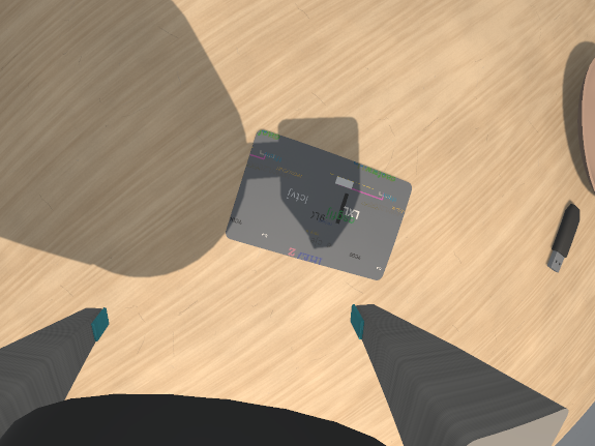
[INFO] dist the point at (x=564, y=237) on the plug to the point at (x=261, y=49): 232 millimeters.
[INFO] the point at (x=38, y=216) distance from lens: 151 millimeters.
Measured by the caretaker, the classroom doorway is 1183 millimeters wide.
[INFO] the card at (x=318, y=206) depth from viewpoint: 181 millimeters.
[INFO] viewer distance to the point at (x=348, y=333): 197 millimeters.
